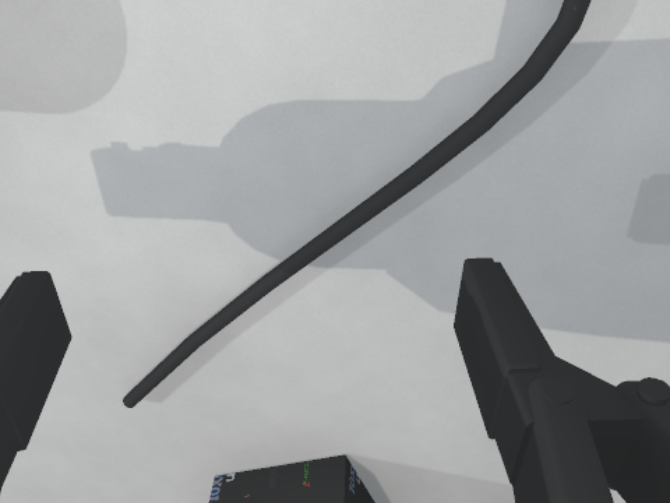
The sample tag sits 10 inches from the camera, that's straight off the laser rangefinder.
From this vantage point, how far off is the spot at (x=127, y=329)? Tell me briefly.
In camera coordinates, the spot at (x=127, y=329) has a depth of 8.7 inches.

